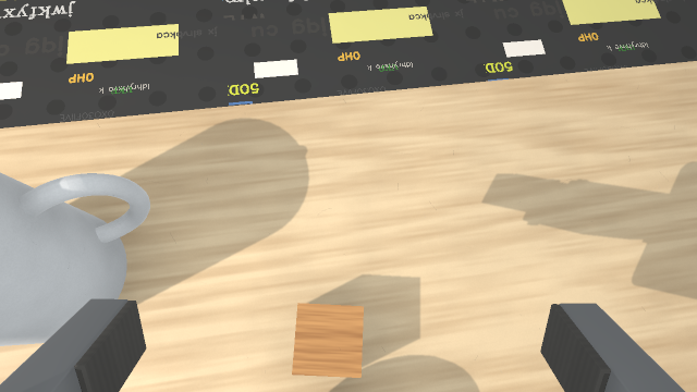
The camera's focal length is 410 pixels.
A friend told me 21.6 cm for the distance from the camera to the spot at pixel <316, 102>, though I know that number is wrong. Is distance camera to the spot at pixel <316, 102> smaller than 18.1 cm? No.
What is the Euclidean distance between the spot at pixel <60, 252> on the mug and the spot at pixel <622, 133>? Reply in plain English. Around 35.2 cm, point to point.
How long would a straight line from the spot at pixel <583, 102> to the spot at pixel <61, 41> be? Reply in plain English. The distance is about 38 cm.
